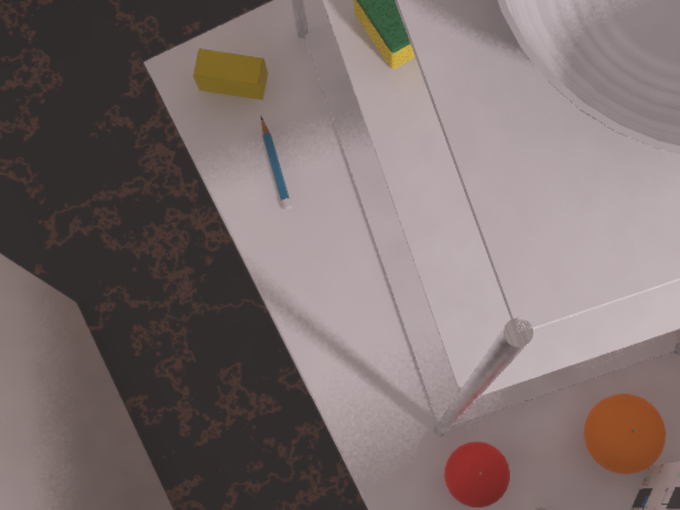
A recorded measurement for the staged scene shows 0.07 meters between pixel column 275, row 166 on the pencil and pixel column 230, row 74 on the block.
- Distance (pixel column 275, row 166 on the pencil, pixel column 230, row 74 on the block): 0.07 meters
